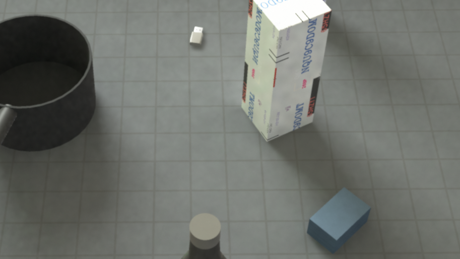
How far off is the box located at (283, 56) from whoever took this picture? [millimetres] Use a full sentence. The distance between the lens and the box located at (283, 56) is 1059 mm.
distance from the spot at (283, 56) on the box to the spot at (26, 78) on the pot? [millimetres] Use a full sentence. The vector from the spot at (283, 56) on the box to the spot at (26, 78) on the pot has a length of 400 mm.
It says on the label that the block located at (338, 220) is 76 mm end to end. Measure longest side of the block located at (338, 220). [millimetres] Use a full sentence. The overall length of the block located at (338, 220) works out to 76 mm.
